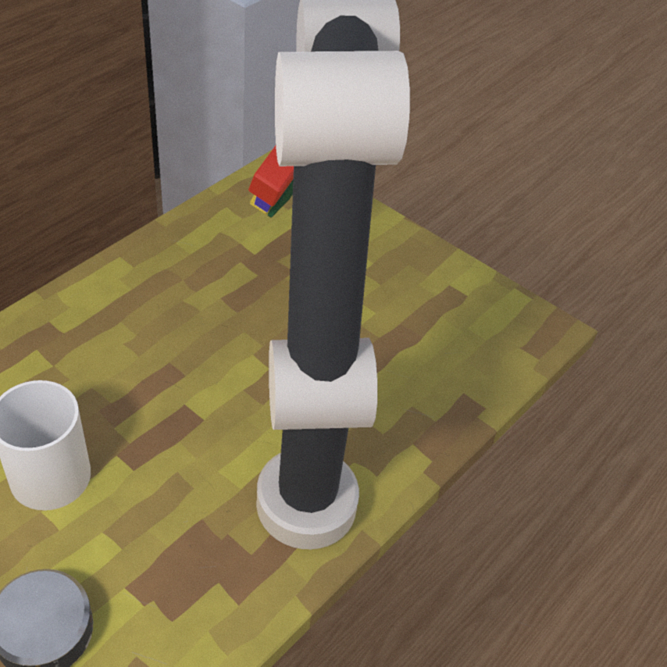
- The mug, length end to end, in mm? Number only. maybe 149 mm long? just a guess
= 123
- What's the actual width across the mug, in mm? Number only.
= 77
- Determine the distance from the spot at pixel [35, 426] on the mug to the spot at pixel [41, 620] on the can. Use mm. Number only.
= 203
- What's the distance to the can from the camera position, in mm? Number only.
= 741
